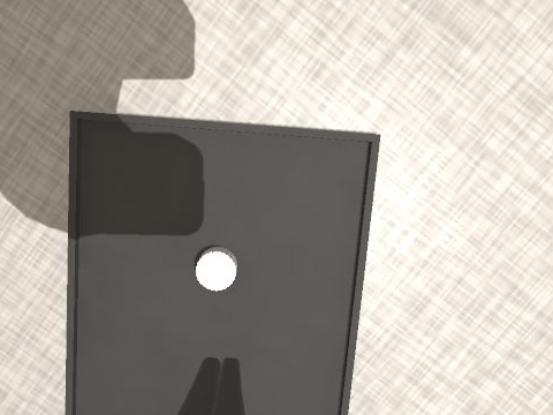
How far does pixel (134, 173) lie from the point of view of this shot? 13.4 inches
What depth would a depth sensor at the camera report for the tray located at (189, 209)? 13.6 inches
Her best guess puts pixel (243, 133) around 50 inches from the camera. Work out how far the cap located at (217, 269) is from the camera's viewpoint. 13.2 inches
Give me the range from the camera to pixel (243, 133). 13.3 inches
